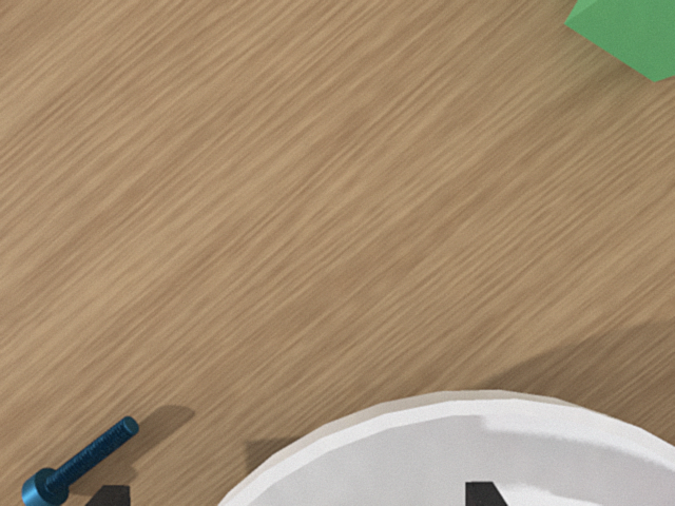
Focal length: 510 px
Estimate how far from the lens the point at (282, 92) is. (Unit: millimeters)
138
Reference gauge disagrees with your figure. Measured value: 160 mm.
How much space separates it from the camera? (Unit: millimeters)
160
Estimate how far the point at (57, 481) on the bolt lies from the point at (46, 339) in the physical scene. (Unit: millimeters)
44
